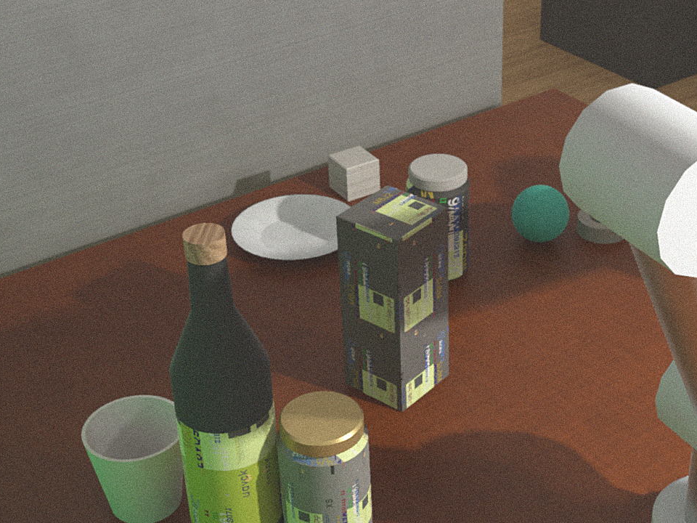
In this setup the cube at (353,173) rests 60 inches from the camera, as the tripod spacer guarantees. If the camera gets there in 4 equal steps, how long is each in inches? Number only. 15
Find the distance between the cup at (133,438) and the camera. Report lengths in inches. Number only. 43.7
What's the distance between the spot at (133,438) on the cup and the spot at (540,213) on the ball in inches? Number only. 21.1
